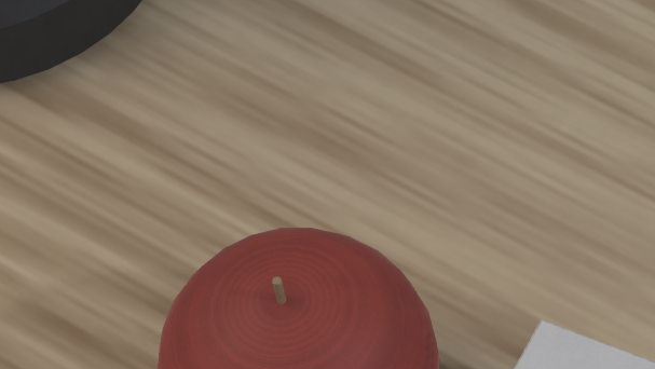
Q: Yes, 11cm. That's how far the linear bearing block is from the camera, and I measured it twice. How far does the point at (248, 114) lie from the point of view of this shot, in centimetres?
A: 104.6
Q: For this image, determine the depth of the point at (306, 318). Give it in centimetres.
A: 91.7
